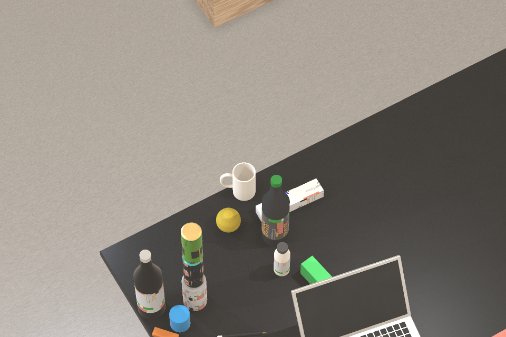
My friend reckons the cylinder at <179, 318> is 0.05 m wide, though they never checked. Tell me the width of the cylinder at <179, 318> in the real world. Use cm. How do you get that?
Distance: about 424.3 cm
Opposite edges: (169, 318), (190, 318)
Size in the image = 190 - 169 = 21 px
Focal length: about 1580 px
Real size = distance * size in the image / focal length = 424.3 * 21 / 1580 = 5.6 cm
